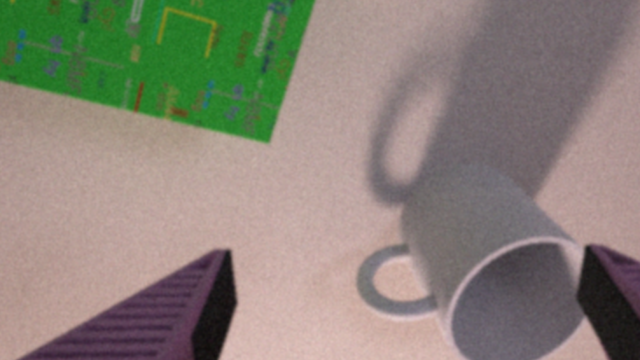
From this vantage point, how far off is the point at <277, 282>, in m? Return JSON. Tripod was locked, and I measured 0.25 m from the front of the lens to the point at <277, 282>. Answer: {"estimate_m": 0.25}
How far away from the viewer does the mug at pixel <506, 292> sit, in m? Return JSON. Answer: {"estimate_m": 0.245}
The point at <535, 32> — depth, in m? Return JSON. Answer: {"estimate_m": 0.212}
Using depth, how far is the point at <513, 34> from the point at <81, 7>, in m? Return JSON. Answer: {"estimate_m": 0.163}
